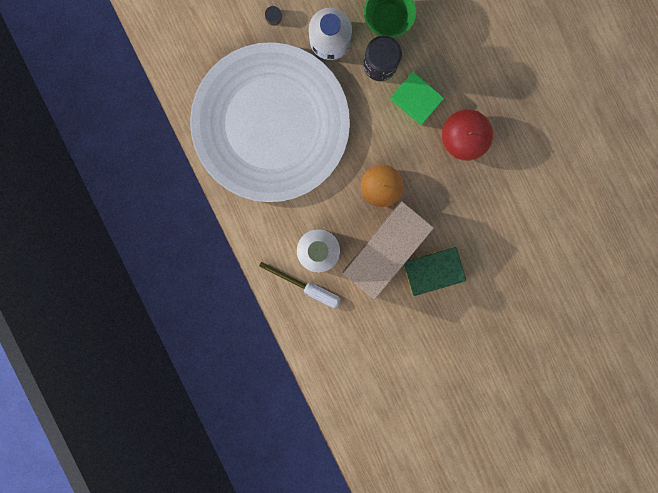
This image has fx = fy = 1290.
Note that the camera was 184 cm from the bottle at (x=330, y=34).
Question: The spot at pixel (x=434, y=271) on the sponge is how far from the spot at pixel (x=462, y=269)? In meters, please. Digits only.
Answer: 0.04

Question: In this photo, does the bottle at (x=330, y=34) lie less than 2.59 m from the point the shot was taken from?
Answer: Yes.

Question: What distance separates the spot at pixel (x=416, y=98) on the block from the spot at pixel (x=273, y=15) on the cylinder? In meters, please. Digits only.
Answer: 0.25

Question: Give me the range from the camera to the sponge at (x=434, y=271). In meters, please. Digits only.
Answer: 1.98

